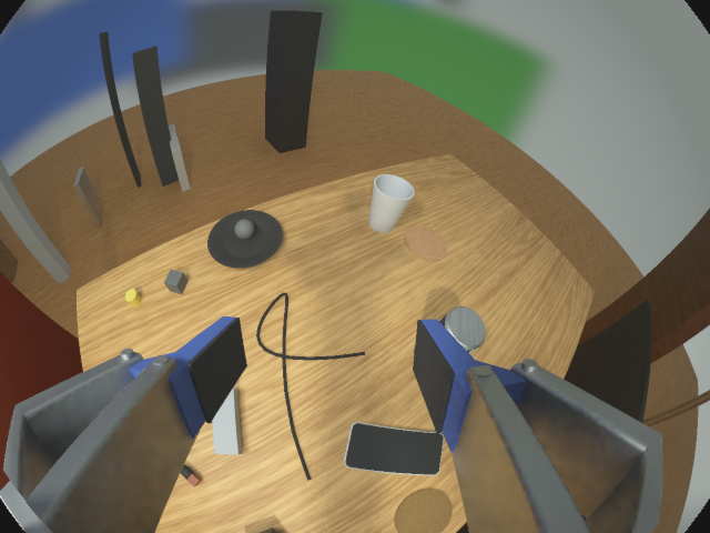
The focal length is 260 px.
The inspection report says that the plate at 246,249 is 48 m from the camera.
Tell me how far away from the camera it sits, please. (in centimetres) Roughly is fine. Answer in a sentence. About 48 cm, going by the photo. Is 48 m a typo?
